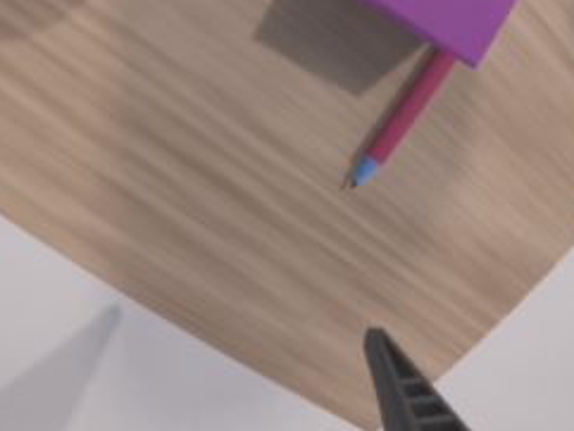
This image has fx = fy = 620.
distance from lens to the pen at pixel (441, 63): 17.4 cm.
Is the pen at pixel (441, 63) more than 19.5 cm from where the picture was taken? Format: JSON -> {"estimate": false}
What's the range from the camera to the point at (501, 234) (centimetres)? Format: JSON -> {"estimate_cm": 21.4}
